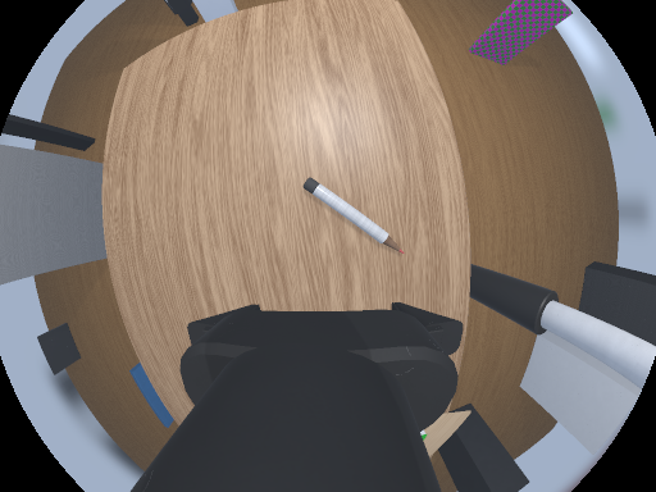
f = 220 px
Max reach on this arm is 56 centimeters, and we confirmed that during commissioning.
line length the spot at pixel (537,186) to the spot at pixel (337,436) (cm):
172
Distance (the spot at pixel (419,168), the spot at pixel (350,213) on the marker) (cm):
10
